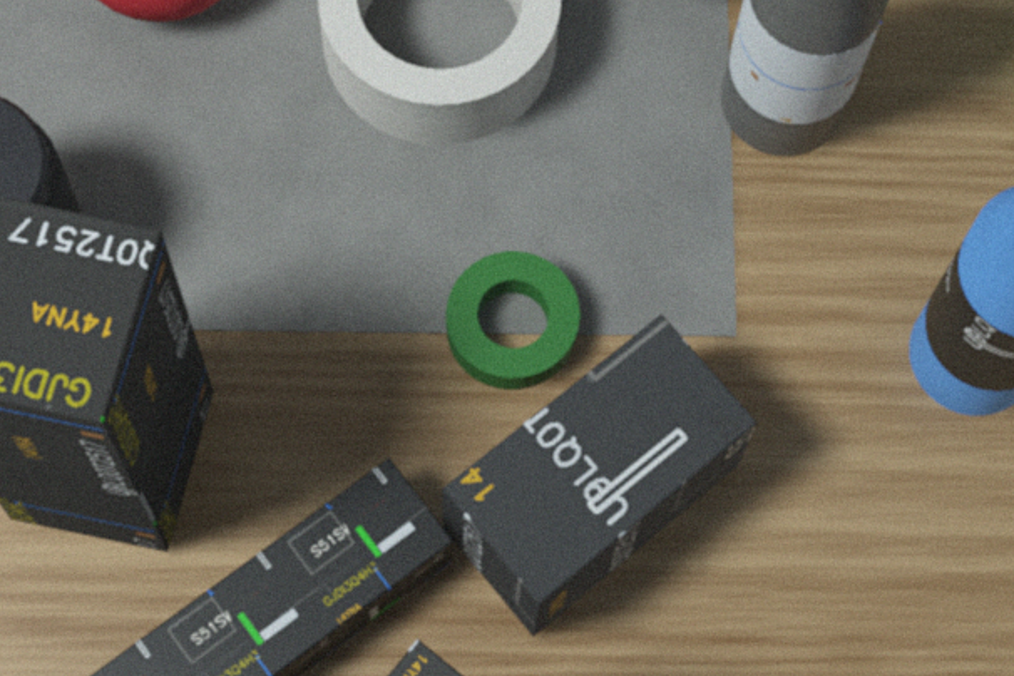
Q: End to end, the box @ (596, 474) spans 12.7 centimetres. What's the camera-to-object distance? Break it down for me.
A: Physical span ≈ 12.7 cm (given)
Edges: (479, 569), (713, 374)
Span in pixels = √((713 - 479)² + (569 - 374)²) = 305 px
Focal length ≈ 2320 px
Depth = focal length · physical span / span in pixels = 2320 · 12.7 / 305 = 96.6 cm
